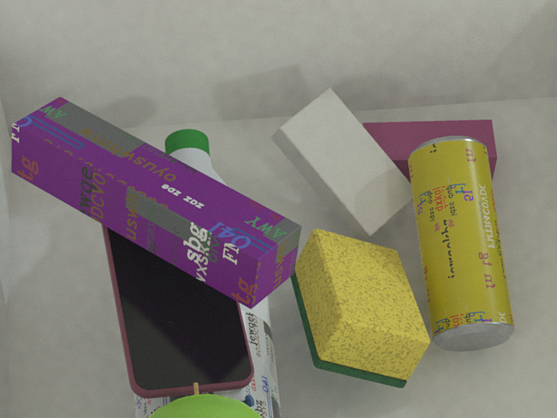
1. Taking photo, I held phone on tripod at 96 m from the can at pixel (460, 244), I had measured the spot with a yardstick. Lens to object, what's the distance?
It looks closer to 95.6 centimeters, so I'd double-check that 96 m.
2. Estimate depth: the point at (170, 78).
It's about 104.7 centimeters away.
